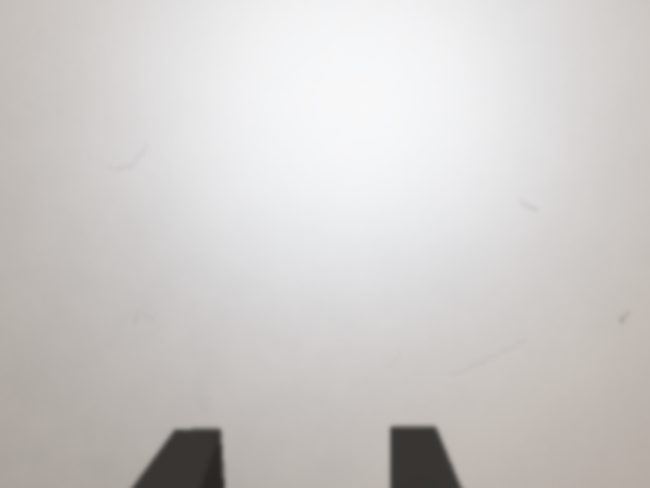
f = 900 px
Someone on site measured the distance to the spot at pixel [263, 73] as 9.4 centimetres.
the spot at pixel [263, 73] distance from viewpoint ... 9.4 centimetres
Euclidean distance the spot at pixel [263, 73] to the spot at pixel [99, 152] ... 2 centimetres
